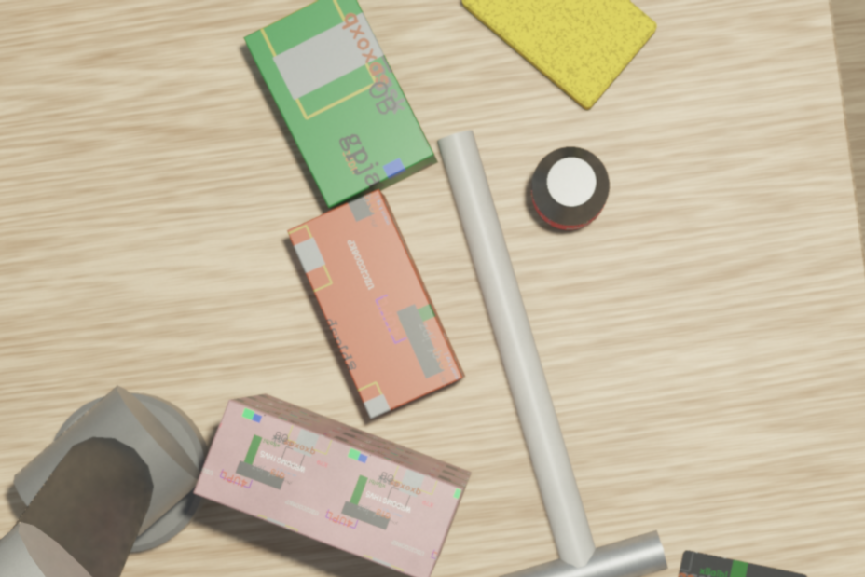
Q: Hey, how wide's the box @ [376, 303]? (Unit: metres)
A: 0.07 metres
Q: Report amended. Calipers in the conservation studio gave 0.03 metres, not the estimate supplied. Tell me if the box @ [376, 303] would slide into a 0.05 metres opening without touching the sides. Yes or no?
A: yes
